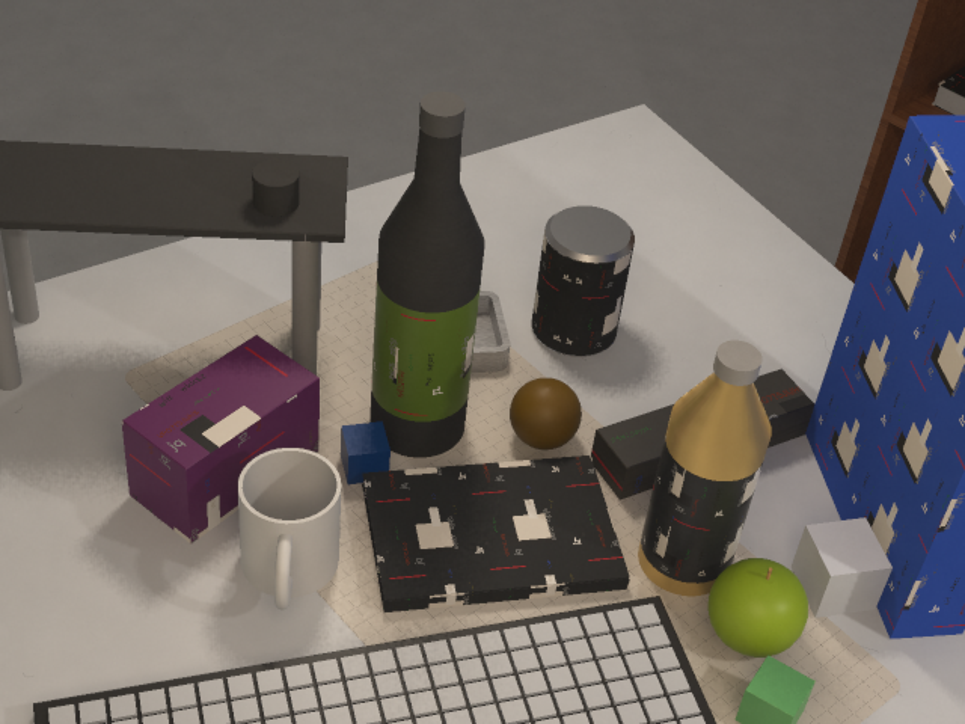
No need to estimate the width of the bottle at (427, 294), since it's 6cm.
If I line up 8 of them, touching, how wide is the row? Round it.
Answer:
48cm
